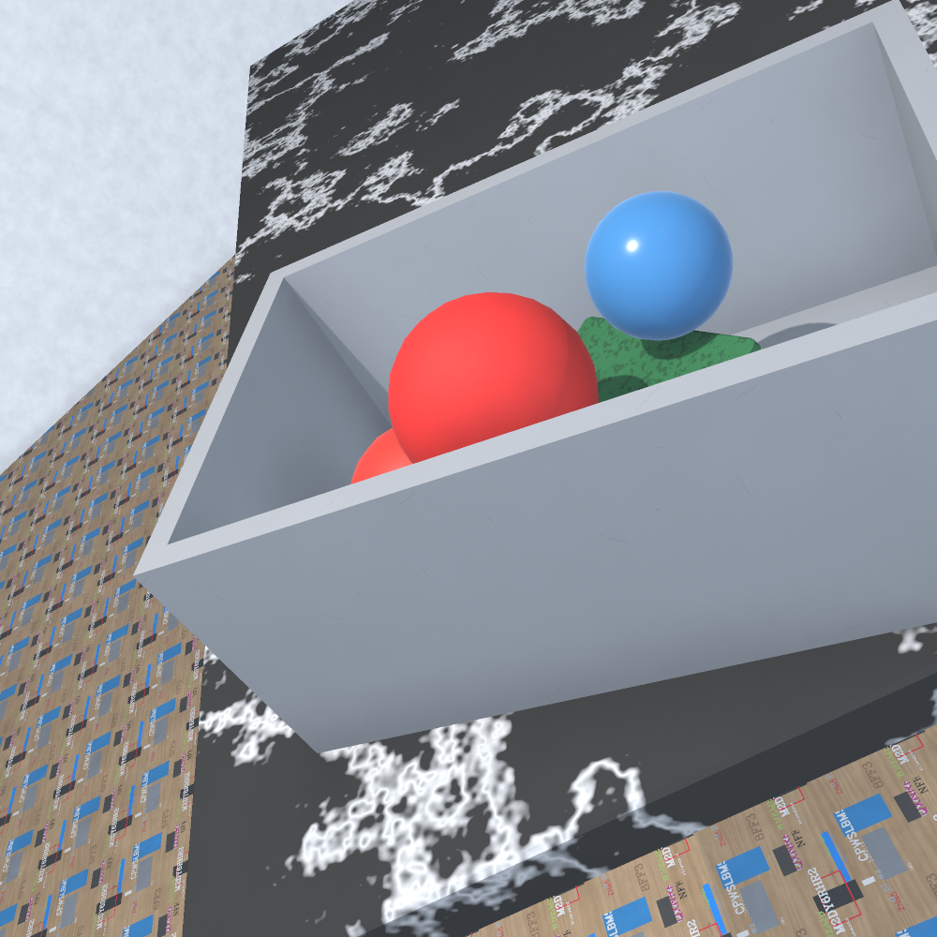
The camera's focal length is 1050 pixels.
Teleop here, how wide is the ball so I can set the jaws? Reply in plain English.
The width across the ball works out to 5.5 cm.
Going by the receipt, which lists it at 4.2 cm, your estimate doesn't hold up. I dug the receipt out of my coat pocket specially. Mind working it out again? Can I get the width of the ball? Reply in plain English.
For the ball, the width is 4.2 cm.
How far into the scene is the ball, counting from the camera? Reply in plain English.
The ball sits 29.1 cm from the camera.
